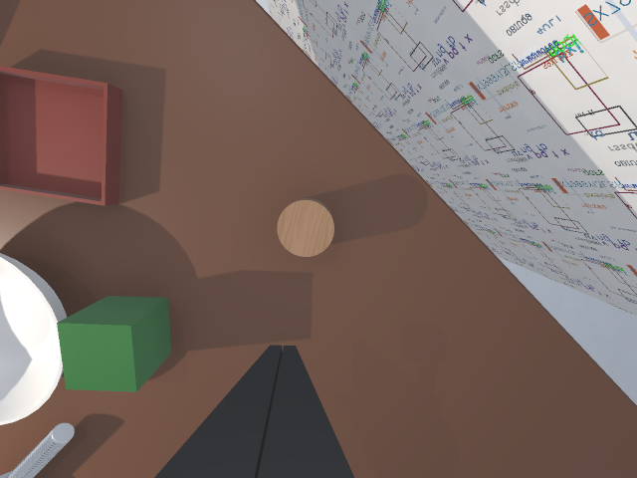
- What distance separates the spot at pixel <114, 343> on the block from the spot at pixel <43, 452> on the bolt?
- Around 173 mm.
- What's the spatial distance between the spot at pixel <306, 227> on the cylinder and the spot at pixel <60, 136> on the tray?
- Estimated: 224 mm.
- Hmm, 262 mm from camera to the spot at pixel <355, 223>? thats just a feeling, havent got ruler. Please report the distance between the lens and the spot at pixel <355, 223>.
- Close to 272 mm.
